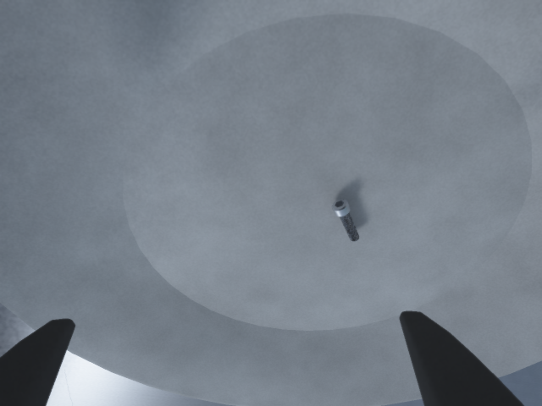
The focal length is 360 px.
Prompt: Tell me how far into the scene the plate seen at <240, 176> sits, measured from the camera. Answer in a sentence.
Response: That's 12.8 cm.

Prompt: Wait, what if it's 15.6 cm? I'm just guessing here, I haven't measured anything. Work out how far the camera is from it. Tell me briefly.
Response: Around 12.8 cm.

